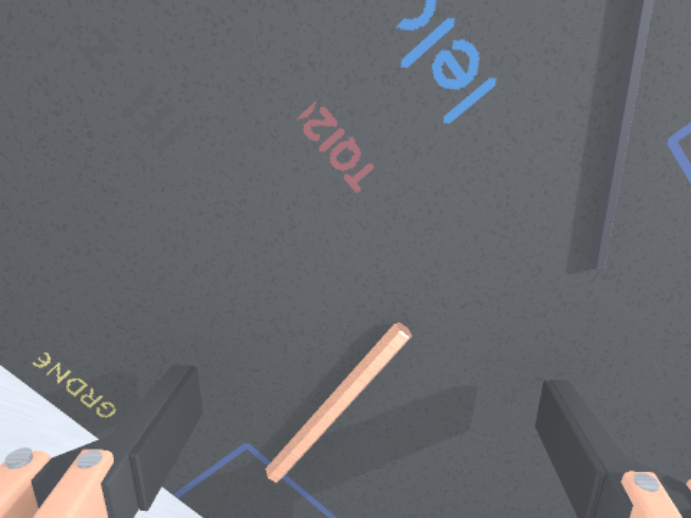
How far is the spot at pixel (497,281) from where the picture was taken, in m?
0.133 m.

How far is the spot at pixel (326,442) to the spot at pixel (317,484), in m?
0.02 m.

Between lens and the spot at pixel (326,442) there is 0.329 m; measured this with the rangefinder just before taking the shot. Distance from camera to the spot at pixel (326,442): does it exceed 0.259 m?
Yes.

